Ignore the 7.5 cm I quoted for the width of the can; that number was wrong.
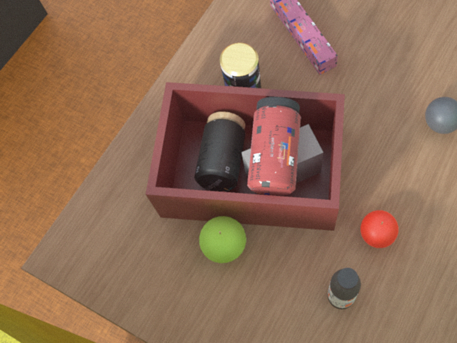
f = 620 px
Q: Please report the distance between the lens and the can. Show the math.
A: Physical size: about 6.4 cm
Opposite edges: (221, 68), (258, 64)
Apparent size = sqrt((258 - 221)^2 + (68 - 64)^2) = 37 px
Distance from the camera = focal length * physical size / apparent size = 620 * 6.4 / 37 = 107.2 cm
